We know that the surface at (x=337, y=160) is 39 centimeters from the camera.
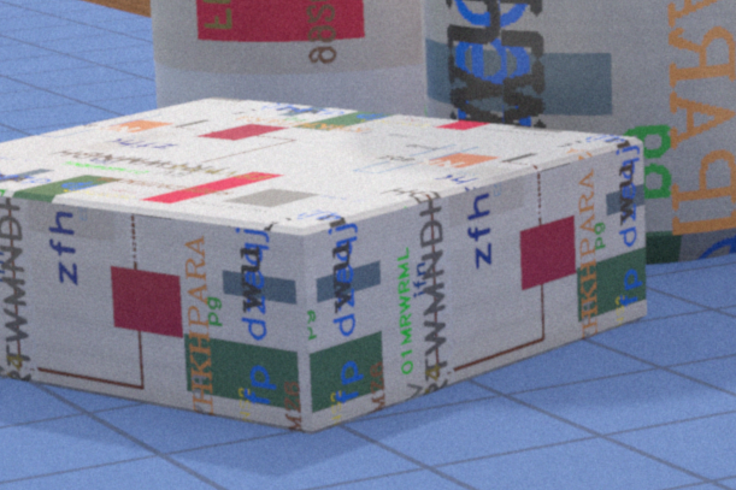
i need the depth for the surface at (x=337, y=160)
No need to estimate: it's 39 centimeters.

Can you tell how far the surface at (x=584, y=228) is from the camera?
39 centimeters.

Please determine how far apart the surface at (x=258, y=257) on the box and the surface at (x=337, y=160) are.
It comes to 4 centimeters.

